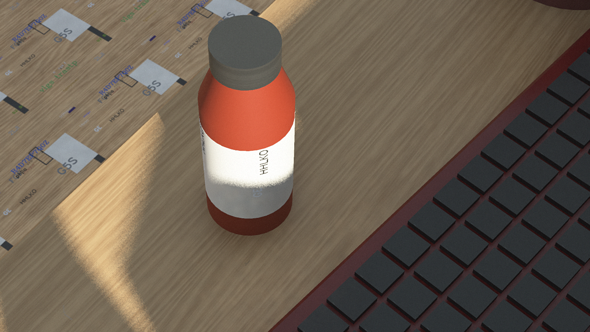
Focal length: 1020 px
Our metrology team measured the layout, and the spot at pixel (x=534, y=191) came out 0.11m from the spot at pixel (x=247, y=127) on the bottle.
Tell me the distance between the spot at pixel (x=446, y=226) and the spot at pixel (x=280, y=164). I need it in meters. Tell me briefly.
Straight line: 0.061m.
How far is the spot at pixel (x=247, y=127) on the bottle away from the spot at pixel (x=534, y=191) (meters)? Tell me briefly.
I get 0.11m.
